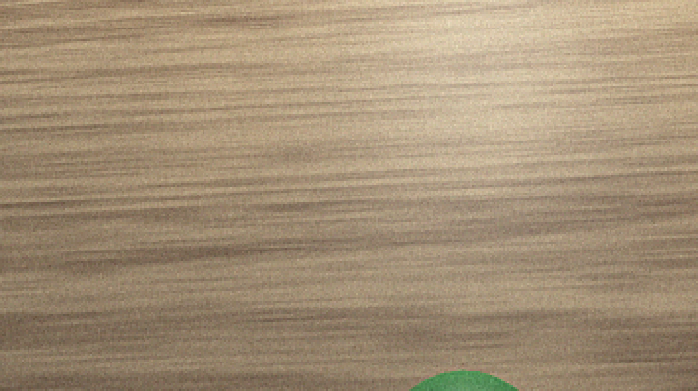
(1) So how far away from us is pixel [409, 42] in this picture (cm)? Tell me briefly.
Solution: Roughly 26.5 centimetres.
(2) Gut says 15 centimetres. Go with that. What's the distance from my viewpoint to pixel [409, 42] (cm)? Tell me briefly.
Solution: Somewhere near 26.5 centimetres.
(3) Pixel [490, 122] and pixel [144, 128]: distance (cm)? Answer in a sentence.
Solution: It comes to 13.4 centimetres.
